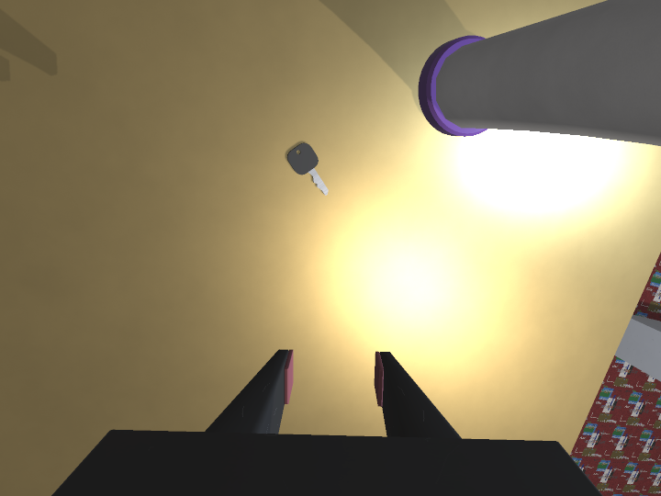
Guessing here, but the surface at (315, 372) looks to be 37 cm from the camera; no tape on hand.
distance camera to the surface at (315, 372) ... 47.1 cm
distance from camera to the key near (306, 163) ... 40.6 cm
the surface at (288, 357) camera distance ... 15.9 cm
